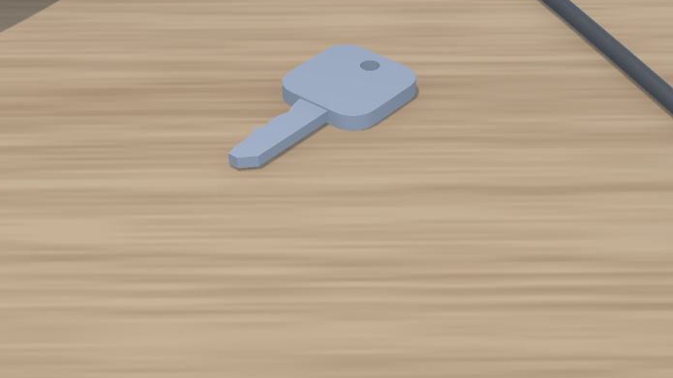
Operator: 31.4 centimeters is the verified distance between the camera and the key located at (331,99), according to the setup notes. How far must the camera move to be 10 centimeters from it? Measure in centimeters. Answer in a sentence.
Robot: Going by the figure you gave, it's 21.4 centimeters.
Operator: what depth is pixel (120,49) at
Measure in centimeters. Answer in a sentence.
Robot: The z-distance from the camera to pixel (120,49) is 33.6 centimeters.
